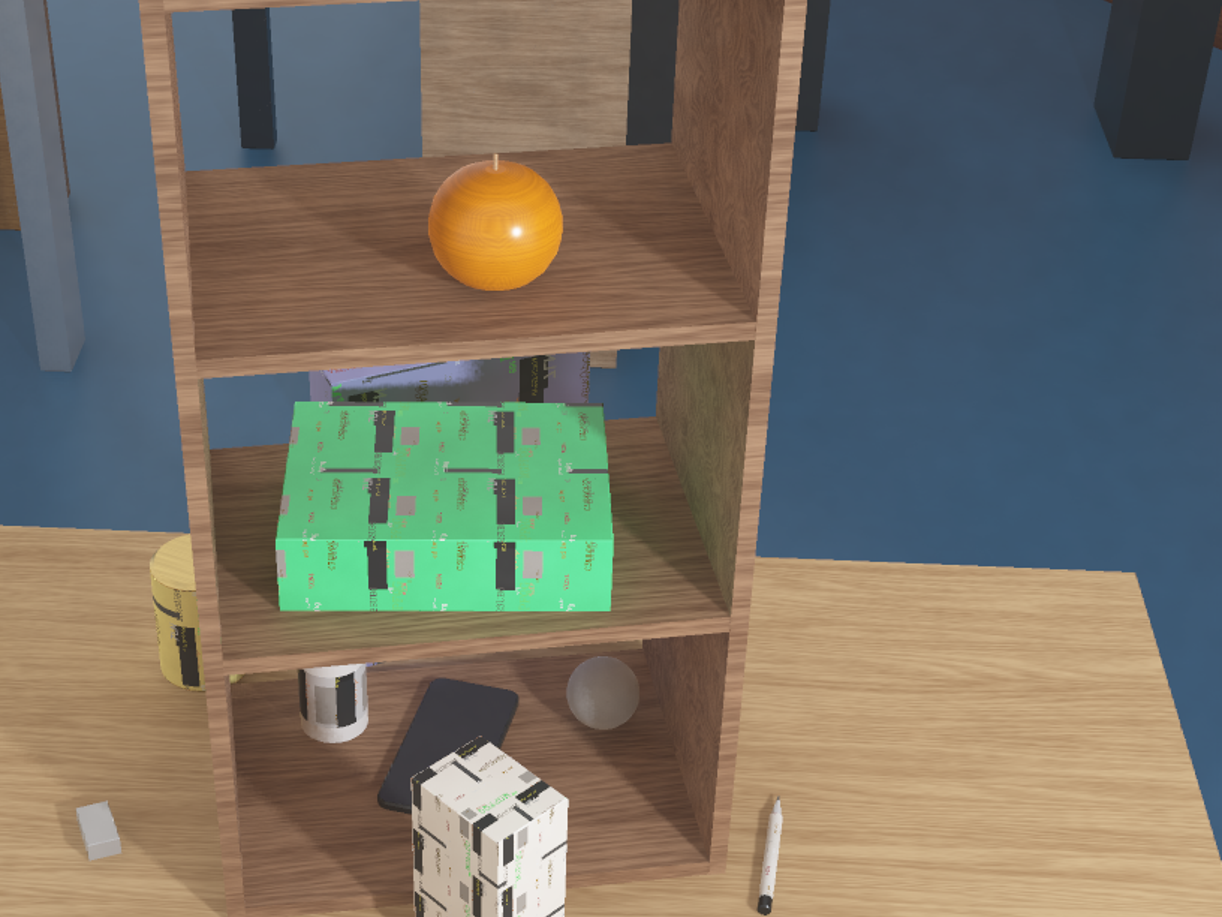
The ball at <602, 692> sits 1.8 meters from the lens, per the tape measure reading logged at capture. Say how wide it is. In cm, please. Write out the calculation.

Depth ≈ 180.0 cm, as given
Opposite edges: (566, 692), (638, 692)
Span in pixels = 638 − 566 = 72 px
Focal length ≈ 2140 px
Real span = depth × span in pixels / focal length = 180.0 × 72 / 2140 = 6.1 cm
